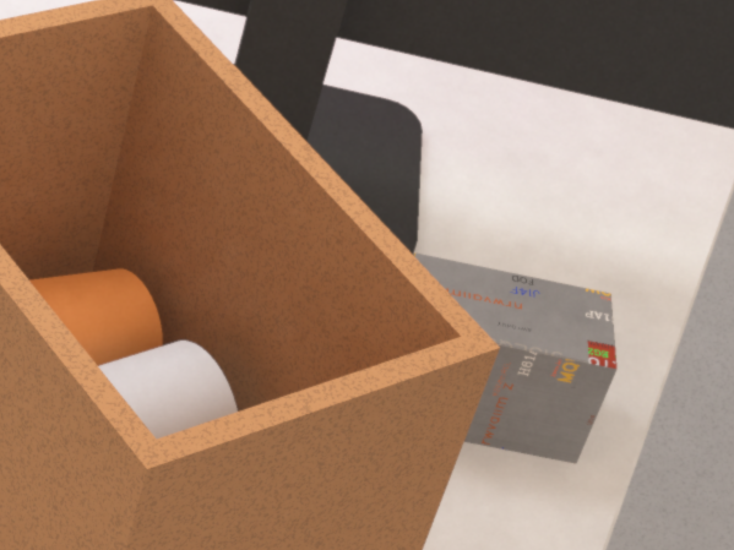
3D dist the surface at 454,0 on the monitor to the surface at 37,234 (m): 0.31
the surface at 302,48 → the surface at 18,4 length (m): 0.25
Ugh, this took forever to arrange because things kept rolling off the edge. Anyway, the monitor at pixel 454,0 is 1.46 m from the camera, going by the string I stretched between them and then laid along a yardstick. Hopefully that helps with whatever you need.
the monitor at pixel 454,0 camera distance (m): 1.46
